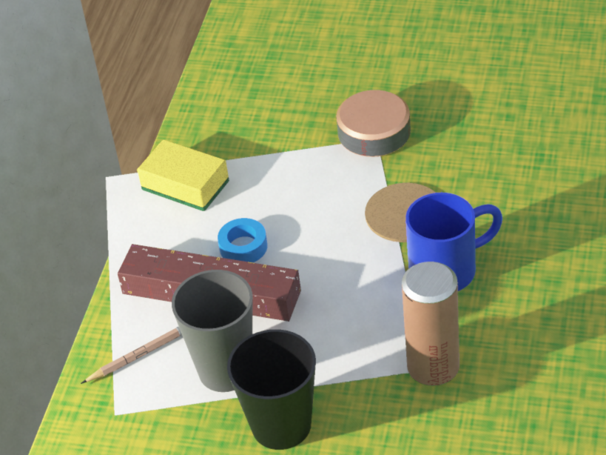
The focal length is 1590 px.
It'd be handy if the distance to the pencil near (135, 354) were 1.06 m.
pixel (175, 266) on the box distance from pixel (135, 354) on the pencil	0.11 m
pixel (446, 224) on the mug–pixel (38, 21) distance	0.88 m
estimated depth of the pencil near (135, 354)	1.64 m
